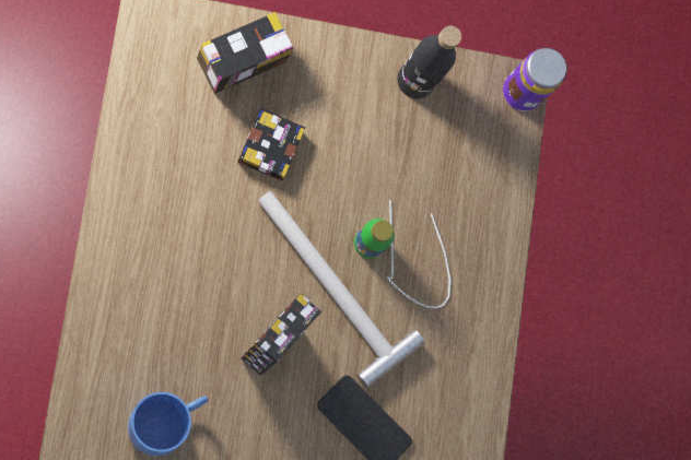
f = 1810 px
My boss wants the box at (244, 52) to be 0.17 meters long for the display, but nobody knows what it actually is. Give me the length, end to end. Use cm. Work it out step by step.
Depth ≈ 269.5 cm
Endpoints: (203, 70), (285, 34)
Apparent span = sqrt((285 - 203)^2 + (70 - 34)^2) = 90 px
Real span = depth * apparent span / focal length = 269.5 * 90 / 1810 = 13.4 cm
